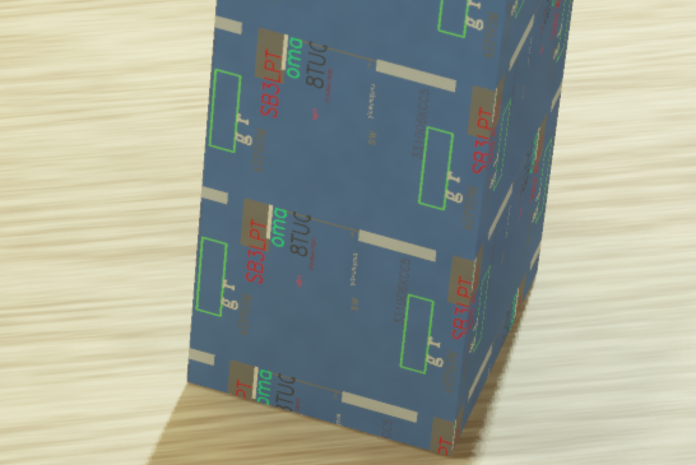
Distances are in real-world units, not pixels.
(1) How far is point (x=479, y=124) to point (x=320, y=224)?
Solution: I'd say 0.06 metres.
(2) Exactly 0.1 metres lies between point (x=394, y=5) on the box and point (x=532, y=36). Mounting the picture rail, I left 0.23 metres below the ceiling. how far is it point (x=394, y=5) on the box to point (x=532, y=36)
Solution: I get 0.1 metres.
